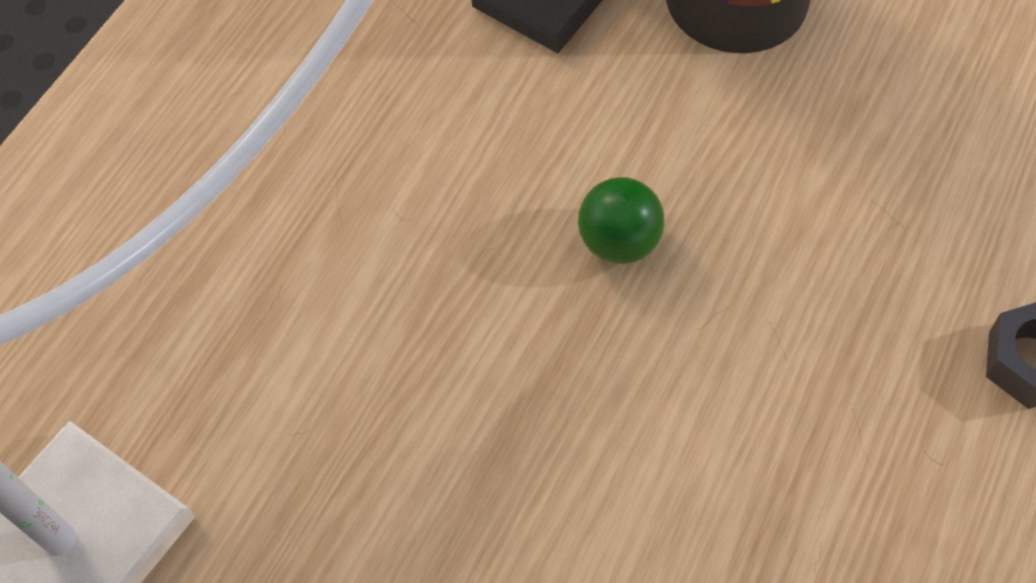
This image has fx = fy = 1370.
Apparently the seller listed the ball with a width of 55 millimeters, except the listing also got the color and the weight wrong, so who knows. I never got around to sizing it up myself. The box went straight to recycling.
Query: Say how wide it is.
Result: The ball has a width of 38 millimeters.
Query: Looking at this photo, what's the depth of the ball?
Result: In camera coordinates, the ball has a depth of 608 millimeters.
